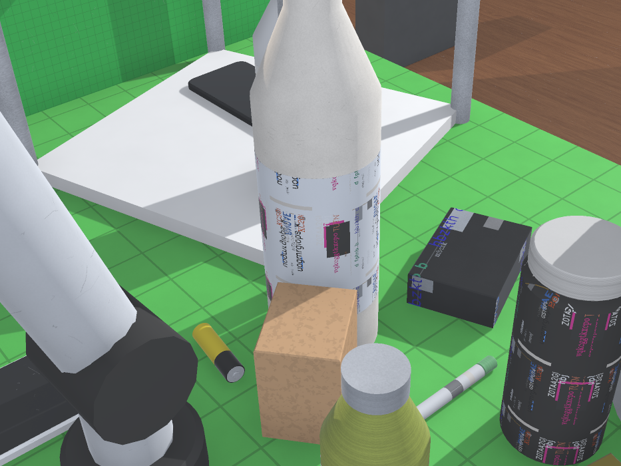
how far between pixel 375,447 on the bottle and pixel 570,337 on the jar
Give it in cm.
12.9 centimetres.
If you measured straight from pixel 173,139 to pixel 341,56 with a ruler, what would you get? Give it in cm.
36.8 centimetres.
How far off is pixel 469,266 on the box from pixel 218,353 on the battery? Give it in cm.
18.7 centimetres.
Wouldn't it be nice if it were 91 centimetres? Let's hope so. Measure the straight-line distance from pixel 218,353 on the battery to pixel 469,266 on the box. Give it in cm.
18.7 centimetres.
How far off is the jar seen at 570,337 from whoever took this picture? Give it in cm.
42.6 centimetres.
